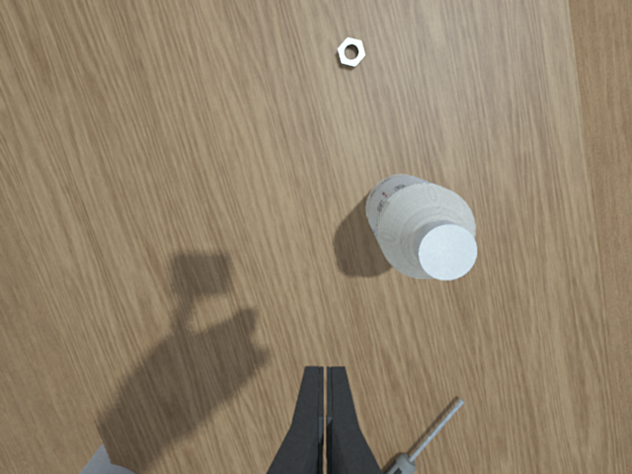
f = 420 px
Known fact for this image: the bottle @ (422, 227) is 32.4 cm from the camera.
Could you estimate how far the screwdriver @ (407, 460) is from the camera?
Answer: ~57.1 cm
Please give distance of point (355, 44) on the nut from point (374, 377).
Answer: ~42 cm
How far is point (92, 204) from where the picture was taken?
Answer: ~53.2 cm
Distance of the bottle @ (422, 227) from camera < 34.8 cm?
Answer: yes
